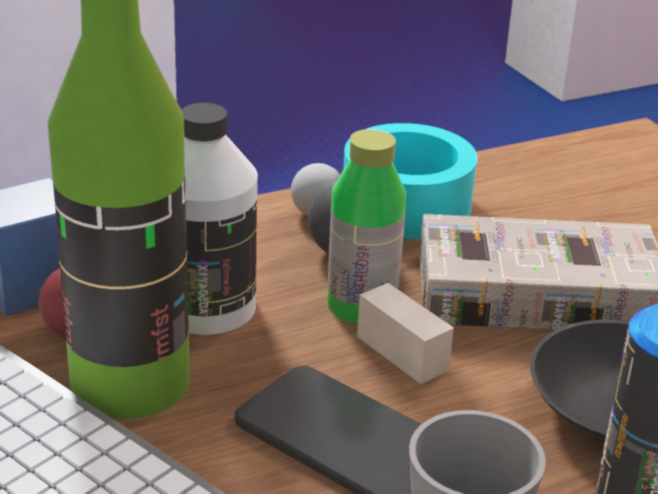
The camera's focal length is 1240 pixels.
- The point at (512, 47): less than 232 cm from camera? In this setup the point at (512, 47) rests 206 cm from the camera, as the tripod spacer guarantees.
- Yes
